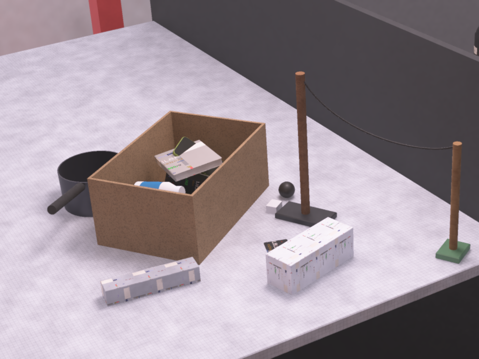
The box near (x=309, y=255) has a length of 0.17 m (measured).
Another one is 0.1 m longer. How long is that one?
0.27 m.
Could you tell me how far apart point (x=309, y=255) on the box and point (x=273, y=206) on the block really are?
0.25 m.
